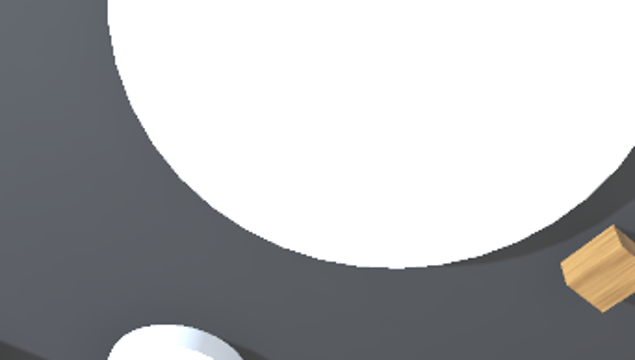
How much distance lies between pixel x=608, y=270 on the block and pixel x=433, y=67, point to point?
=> 14.7 cm.
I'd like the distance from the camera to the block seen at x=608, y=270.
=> 37.2 cm.
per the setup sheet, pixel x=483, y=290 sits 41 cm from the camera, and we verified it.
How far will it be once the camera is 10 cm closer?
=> 31 cm.
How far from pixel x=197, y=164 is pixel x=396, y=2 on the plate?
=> 12.3 cm.
